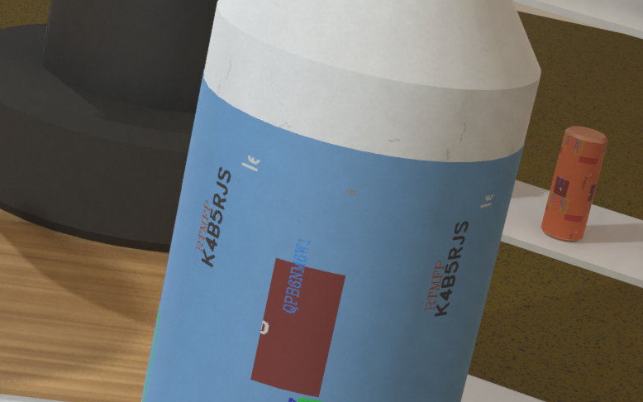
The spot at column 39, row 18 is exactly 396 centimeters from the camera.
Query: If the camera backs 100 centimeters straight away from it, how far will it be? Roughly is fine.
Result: 496 centimeters
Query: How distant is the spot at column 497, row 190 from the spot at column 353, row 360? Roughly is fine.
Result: 4 centimeters
